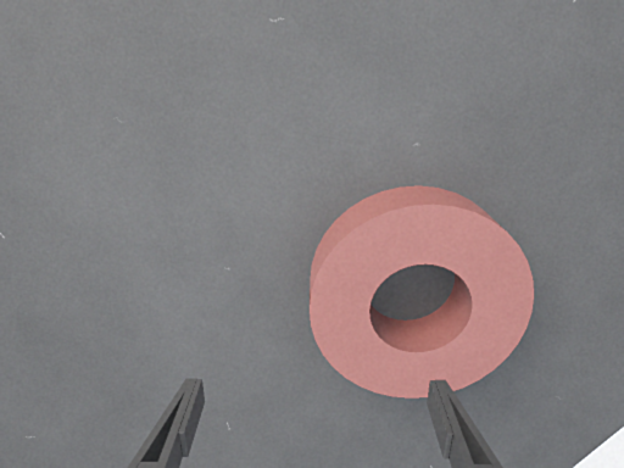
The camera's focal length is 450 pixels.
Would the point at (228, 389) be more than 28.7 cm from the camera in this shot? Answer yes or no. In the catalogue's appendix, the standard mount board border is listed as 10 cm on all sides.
no

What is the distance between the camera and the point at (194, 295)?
roughly 16.1 cm

